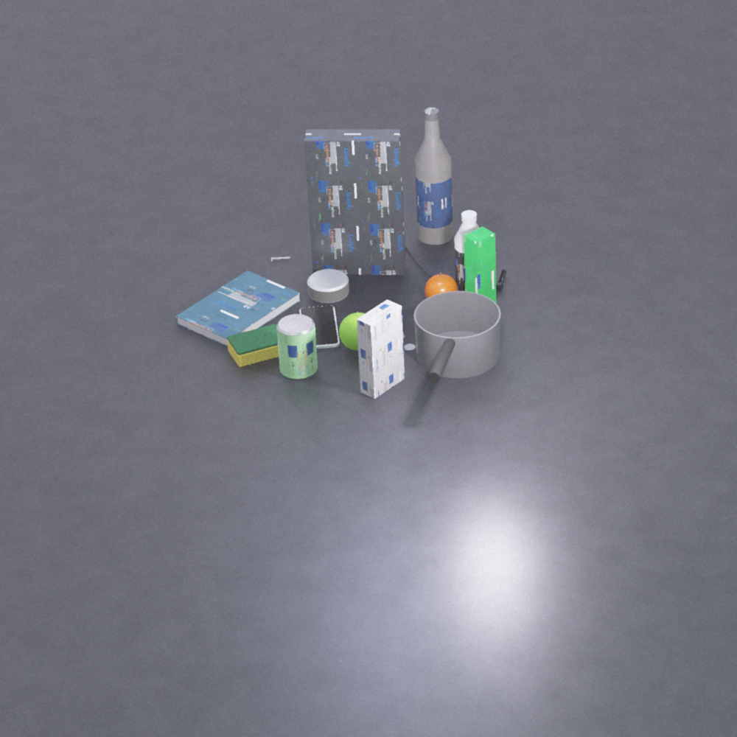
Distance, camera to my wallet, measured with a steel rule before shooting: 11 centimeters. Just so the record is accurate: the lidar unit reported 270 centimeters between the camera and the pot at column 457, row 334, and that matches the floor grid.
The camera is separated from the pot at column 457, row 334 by 270 centimeters.
